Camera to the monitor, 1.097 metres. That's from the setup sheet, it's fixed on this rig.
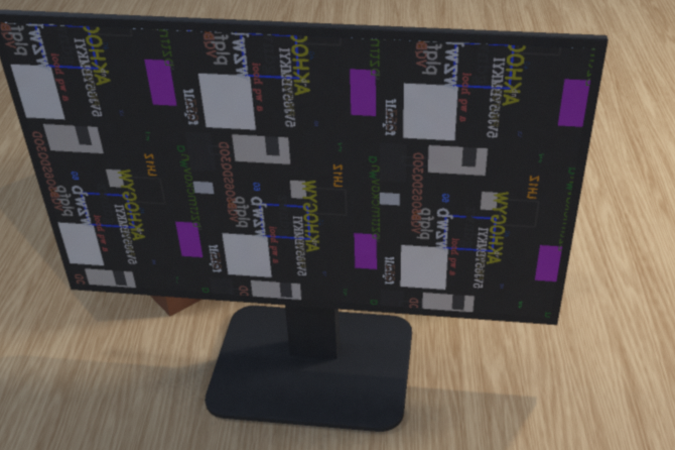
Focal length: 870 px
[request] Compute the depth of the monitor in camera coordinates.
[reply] 1.097 metres
